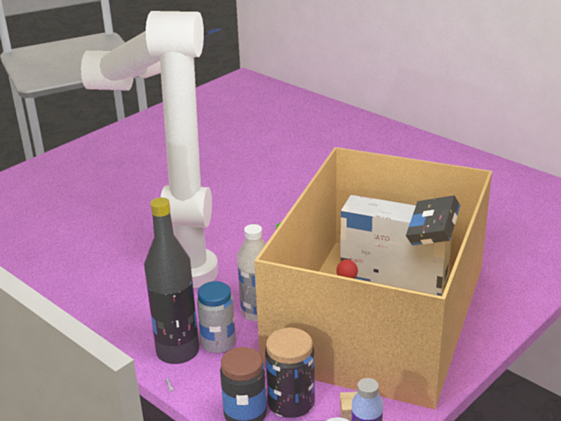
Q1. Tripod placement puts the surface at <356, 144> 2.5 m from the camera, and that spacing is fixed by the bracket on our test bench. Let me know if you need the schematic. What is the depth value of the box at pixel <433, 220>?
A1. The depth is 1.77 m.

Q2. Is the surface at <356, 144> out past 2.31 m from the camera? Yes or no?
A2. Yes

